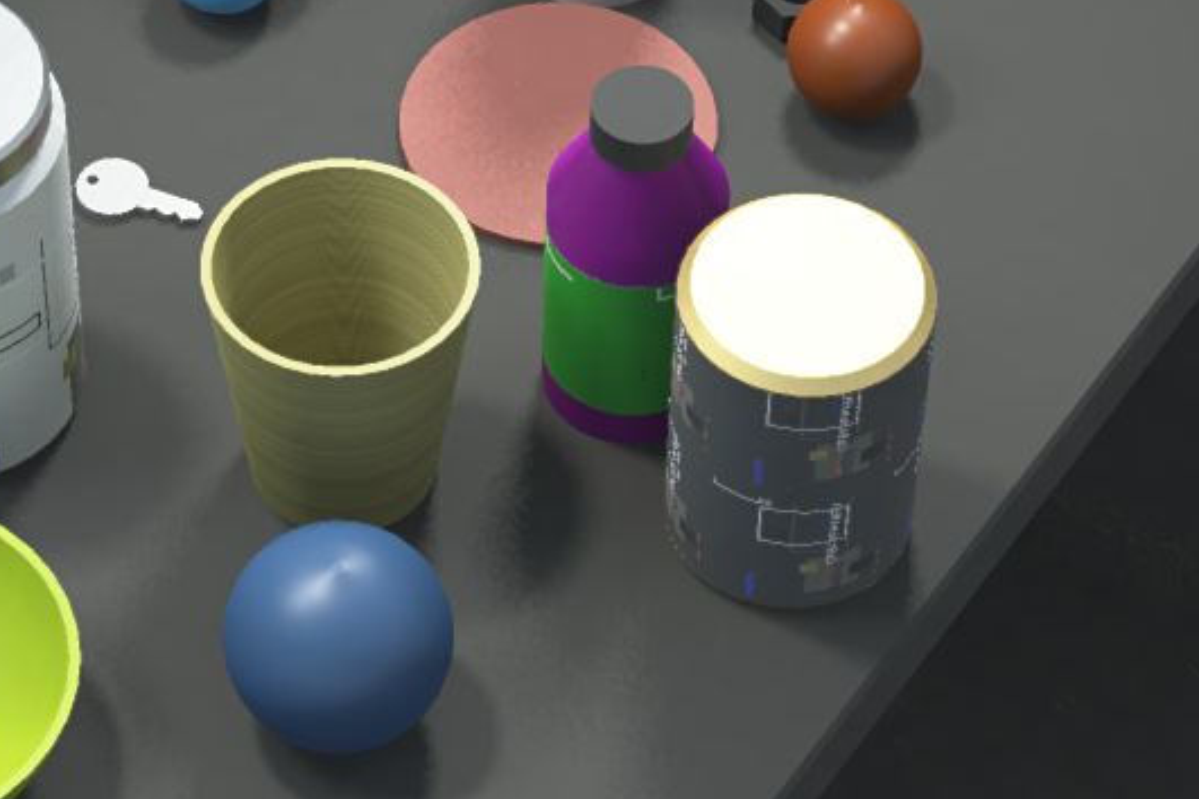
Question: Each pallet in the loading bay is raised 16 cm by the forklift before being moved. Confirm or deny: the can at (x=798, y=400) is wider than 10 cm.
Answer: no

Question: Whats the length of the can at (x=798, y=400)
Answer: 13 cm

